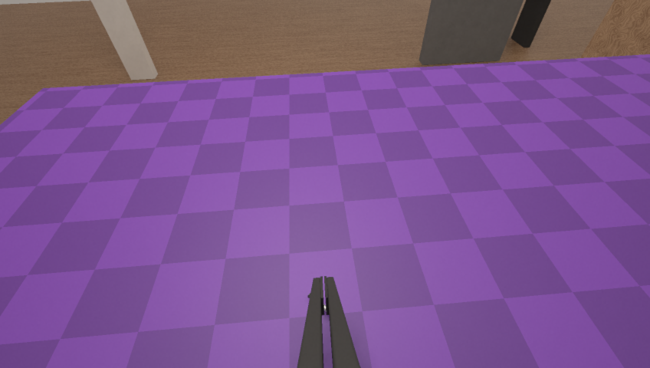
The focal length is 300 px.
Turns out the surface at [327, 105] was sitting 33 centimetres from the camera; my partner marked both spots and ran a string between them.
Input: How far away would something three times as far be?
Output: That comes to 99 centimetres.
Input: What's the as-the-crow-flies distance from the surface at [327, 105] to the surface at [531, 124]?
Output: I get 21 centimetres.
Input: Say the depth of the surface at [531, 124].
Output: The depth is 30 centimetres.
